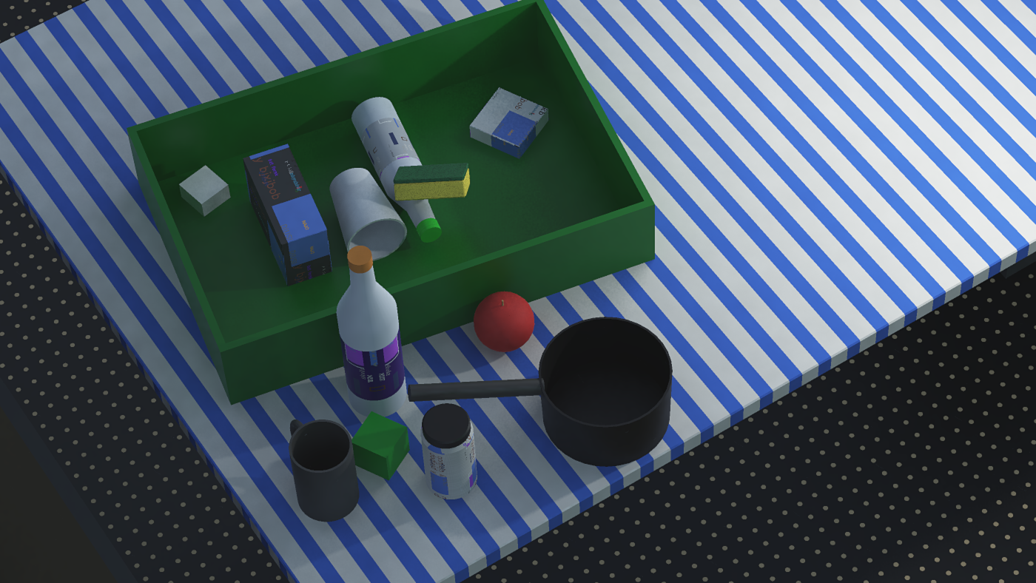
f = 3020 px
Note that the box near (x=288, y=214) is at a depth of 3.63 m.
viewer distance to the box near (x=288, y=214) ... 3.63 m.
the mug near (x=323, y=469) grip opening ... 0.07 m.
